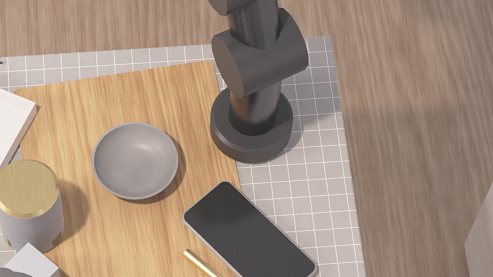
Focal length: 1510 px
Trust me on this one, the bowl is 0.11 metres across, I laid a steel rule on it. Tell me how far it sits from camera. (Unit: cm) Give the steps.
True span = 11.0 cm (from the question)
Opposite edges: (91, 161), (177, 161)
Apparent span = 177 - 91 = 86 px
Distance = focal length * true span / apparent span = 1510 * 11.0 / 86 = 193.1 cm
